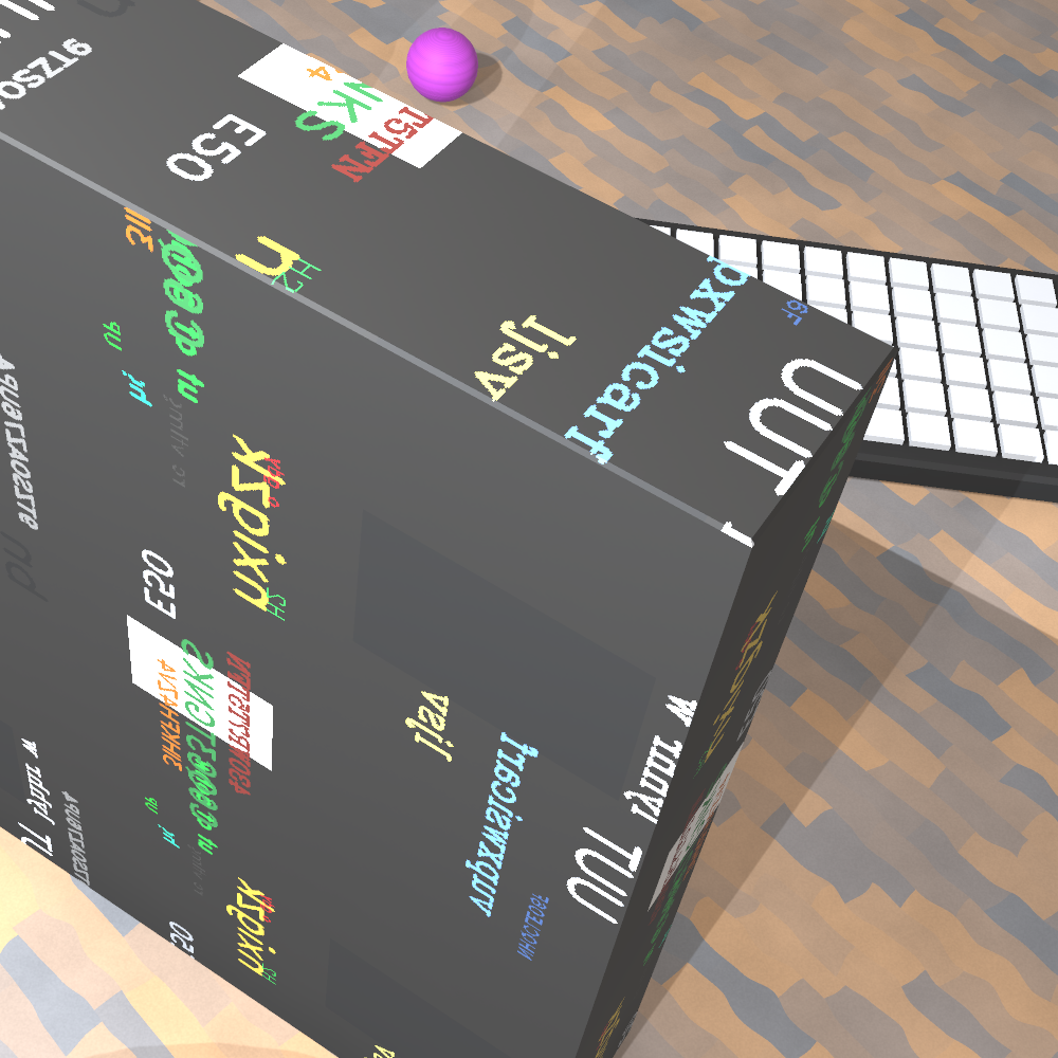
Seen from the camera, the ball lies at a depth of 797 mm.
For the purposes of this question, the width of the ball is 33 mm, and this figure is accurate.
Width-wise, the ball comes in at 33 mm.
